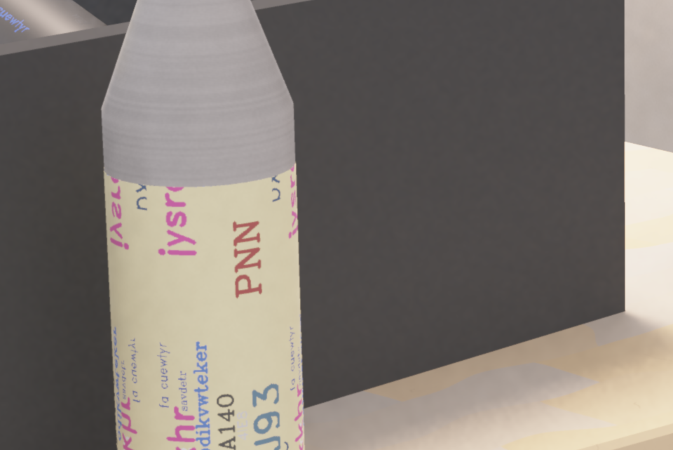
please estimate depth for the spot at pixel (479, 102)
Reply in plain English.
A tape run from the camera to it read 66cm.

From what you told me, 66cm.

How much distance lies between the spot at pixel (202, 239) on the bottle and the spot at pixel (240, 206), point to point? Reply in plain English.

I get 0.9cm.

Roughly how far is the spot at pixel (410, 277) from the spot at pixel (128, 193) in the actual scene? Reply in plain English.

It comes to 12.2cm.

